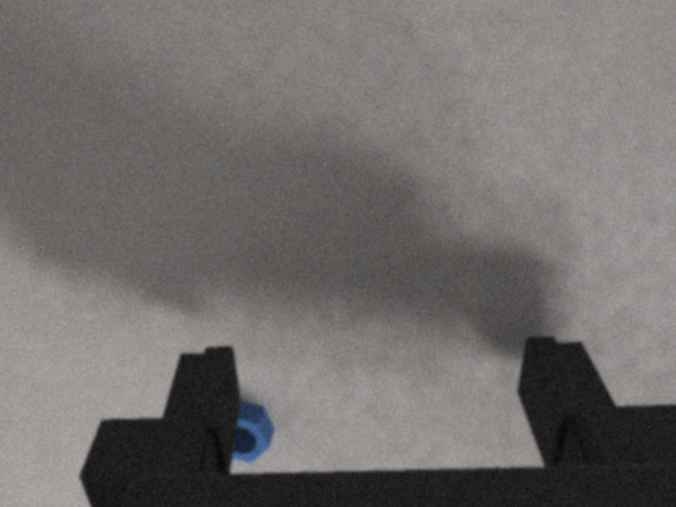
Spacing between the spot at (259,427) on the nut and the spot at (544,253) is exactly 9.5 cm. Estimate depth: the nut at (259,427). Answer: About 18.6 cm
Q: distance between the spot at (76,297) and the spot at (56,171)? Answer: About 4 cm
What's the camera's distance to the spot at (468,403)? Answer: About 18.3 cm
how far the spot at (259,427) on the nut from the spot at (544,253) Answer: 9.5 cm
